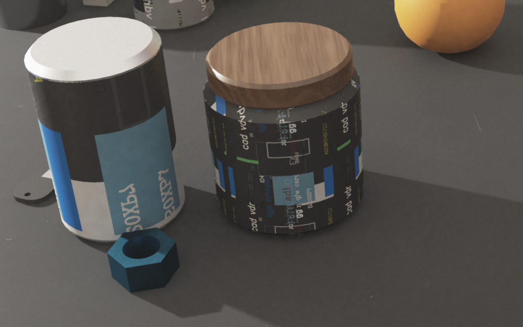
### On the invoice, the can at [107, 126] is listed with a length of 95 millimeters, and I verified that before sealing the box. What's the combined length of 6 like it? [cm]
57 centimetres

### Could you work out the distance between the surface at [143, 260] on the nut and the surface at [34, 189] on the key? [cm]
roughly 9.9 centimetres

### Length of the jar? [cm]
roughly 9.4 centimetres

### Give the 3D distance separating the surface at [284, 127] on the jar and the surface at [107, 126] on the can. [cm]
roughly 7.3 centimetres

